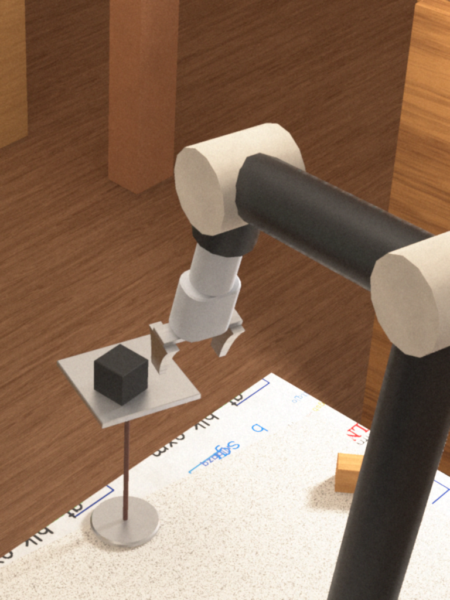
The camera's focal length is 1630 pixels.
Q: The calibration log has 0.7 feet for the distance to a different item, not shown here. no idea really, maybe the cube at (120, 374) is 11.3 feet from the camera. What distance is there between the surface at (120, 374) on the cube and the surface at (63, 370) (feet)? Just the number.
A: 0.3
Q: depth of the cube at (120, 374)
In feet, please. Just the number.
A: 5.8
